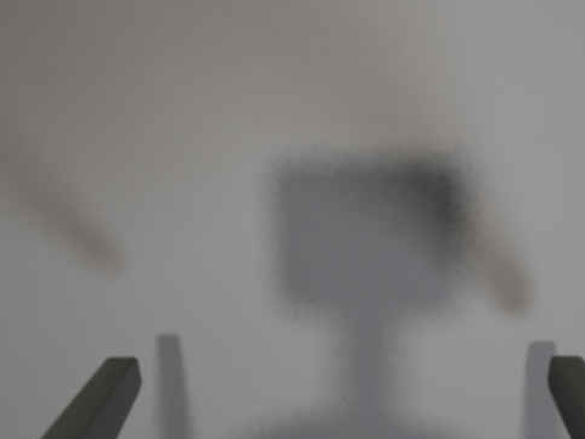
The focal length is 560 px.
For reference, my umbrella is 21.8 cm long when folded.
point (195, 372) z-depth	14.3 cm
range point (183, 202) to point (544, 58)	7.7 cm
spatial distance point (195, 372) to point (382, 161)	7.4 cm
